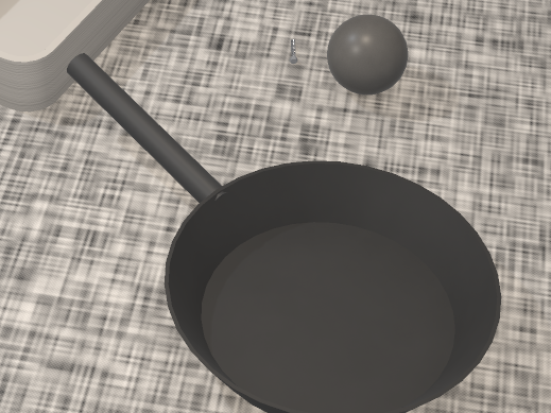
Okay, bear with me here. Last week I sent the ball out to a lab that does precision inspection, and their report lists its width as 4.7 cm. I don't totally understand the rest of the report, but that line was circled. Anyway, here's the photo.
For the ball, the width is 4.7 cm.
